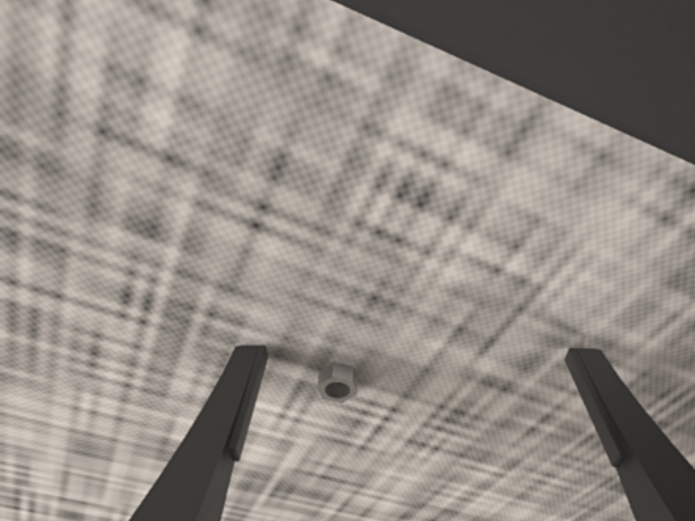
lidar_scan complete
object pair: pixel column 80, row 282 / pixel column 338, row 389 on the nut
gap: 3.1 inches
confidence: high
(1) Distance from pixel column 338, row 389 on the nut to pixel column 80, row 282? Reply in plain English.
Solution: The Euclidean distance from pixel column 338, row 389 on the nut to pixel column 80, row 282 measures 3.1 inches.
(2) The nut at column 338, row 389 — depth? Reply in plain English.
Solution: The nut at column 338, row 389 has a depth from the camera of 5.2 inches.
